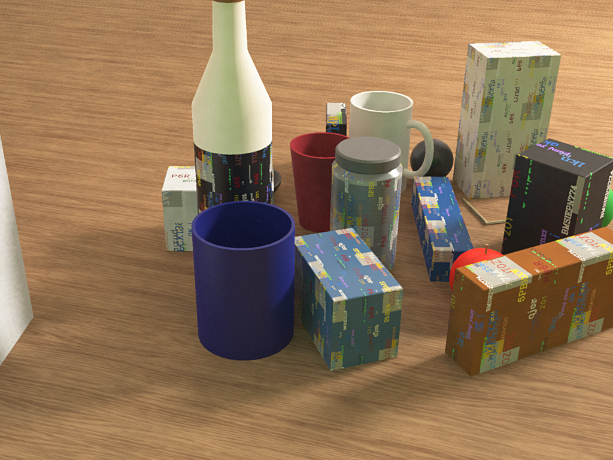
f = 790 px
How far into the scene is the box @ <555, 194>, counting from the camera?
802 mm.

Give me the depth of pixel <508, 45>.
954 mm.

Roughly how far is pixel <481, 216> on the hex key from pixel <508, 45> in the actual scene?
210 mm.

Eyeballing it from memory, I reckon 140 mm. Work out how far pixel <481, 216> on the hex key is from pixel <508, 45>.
210 mm.

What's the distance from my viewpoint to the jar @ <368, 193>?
773 mm.

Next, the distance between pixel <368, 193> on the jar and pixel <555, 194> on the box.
196 mm.

